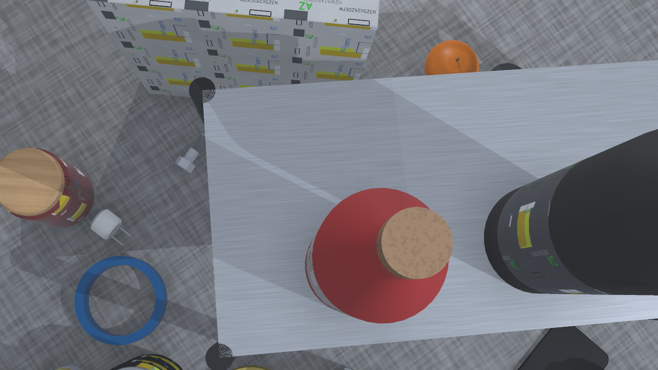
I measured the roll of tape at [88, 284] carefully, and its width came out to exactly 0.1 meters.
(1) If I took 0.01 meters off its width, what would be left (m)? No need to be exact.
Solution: 0.09 meters.
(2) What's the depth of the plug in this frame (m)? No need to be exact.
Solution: 0.87 meters.
